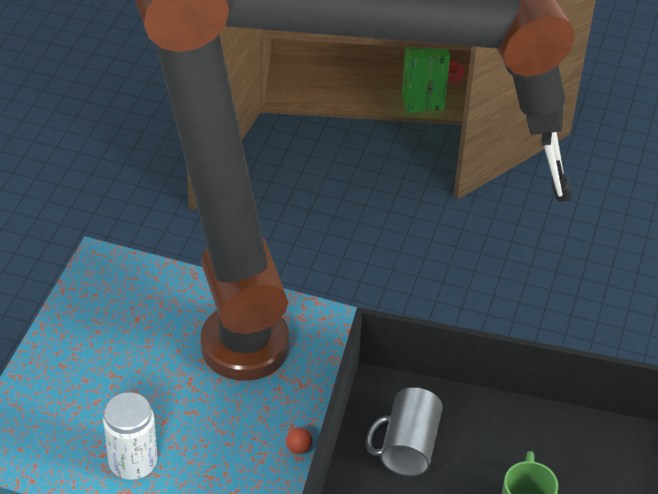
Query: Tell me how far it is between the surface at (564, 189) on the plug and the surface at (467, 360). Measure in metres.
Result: 0.3 m.
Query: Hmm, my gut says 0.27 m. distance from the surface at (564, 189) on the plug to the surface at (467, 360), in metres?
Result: 0.3 m.
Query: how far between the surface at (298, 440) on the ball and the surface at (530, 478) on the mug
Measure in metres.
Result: 0.34 m.
